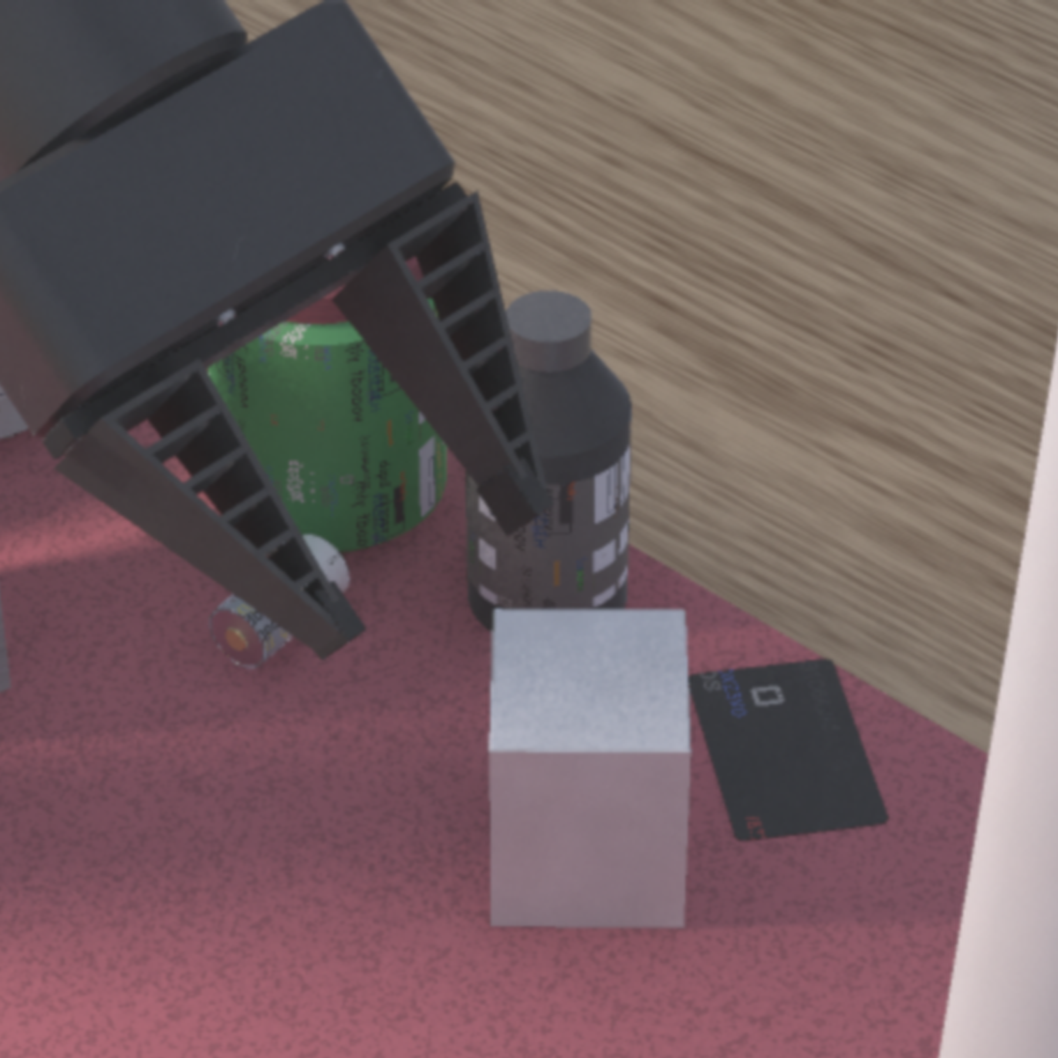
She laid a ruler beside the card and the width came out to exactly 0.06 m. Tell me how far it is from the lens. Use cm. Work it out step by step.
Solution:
Real size = 6.0 cm (as stated)
Edge pixels: (716, 771), (856, 728)
Size in the image = sqrt((856 - 716)**2 + (771 - 728)**2) = 146 px
Focal length ~ 3710 px
Distance from the camera = focal length * real size / size in the image = 3710 * 6.0 / 146 = 152.5 cm
